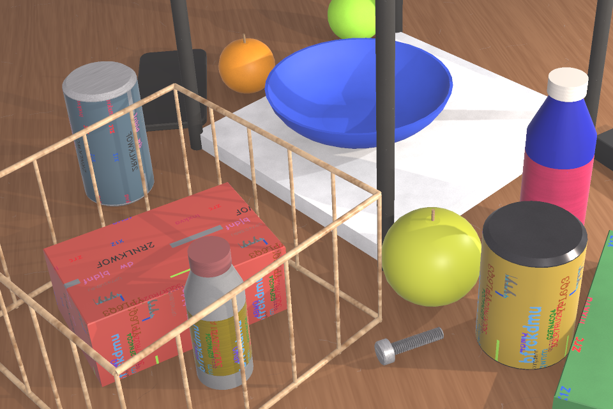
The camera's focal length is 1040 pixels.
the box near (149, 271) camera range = 31.2 inches.
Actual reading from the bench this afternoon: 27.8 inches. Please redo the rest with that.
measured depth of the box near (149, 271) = 27.8 inches.
